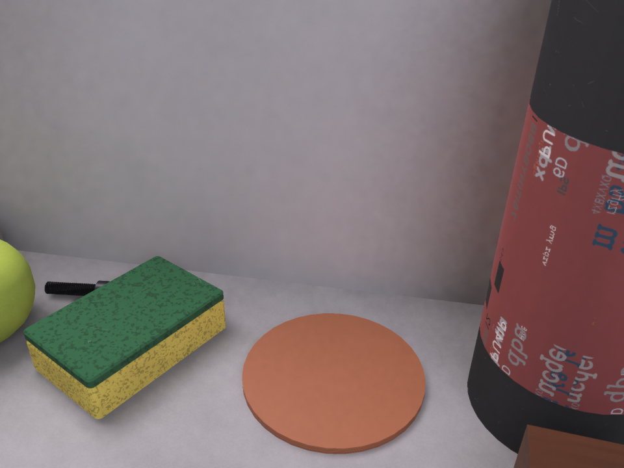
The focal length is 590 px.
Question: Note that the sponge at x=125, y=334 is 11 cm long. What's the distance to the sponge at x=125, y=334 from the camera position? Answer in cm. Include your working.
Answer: Physical size: about 11.0 cm (from the question)
Edge pixels: (51, 382), (196, 276)
Size in the image = sqrt((196 - 51)^2 + (382 - 276)^2) = 180 px
Depth = focal length * physical size / size in the image = 590 * 11.0 / 180 = 36.1 cm
